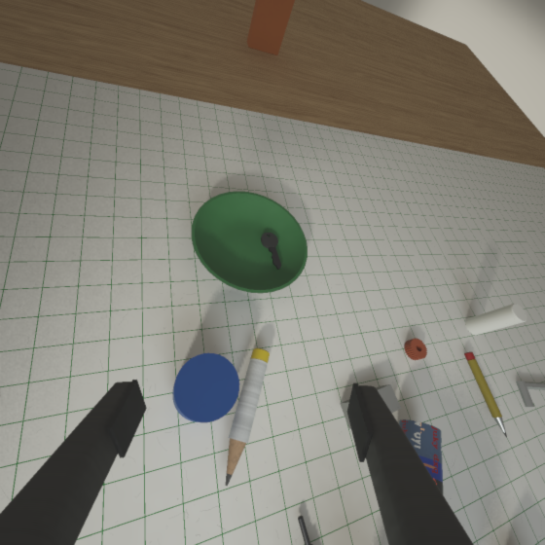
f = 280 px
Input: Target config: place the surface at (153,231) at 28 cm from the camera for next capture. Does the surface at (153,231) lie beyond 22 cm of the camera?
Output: Yep
